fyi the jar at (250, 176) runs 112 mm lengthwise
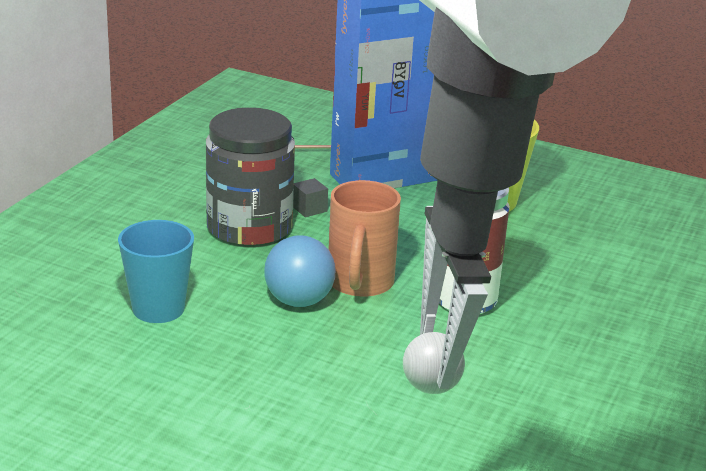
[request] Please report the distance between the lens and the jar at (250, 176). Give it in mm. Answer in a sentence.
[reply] The camera is separated from the jar at (250, 176) by 979 mm.
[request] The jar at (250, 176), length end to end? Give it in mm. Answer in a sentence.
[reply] Along its longest axis, the jar at (250, 176) measures 112 mm.
